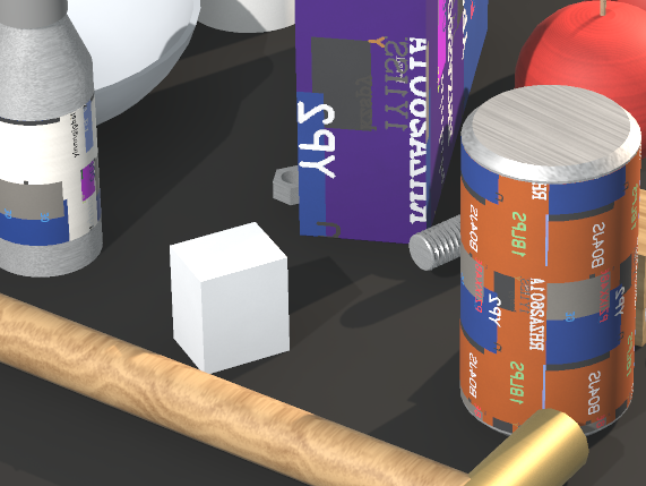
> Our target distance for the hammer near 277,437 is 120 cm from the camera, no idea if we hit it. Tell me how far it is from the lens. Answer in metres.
approx. 1.37 m
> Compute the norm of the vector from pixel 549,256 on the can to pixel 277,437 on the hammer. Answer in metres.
approx. 0.12 m
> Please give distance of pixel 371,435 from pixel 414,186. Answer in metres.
approx. 0.14 m
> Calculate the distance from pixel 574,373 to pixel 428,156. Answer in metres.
approx. 0.15 m
